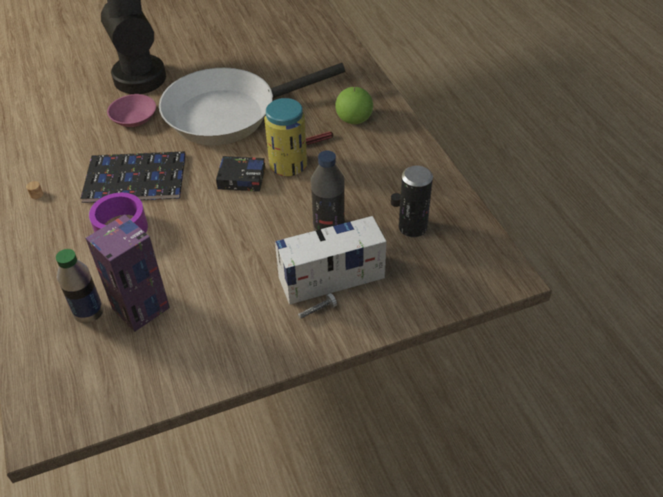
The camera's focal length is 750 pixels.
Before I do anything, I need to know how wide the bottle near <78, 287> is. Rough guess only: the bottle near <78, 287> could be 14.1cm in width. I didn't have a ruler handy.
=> It measures about 4.9cm.
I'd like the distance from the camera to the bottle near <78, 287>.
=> That's 118.1cm.
